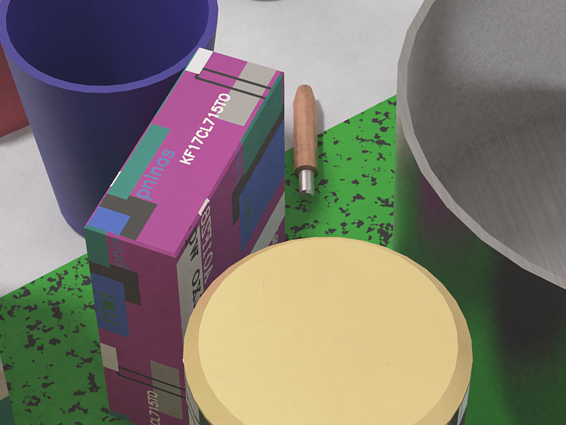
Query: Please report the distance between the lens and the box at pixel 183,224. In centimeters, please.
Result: Approx. 48.6 cm
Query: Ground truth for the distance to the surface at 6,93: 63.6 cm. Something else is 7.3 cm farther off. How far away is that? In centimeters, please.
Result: 70.9 cm
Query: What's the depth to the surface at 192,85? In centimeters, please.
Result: Approx. 52.9 cm
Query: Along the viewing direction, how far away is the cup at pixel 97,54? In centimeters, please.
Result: Approx. 61.3 cm
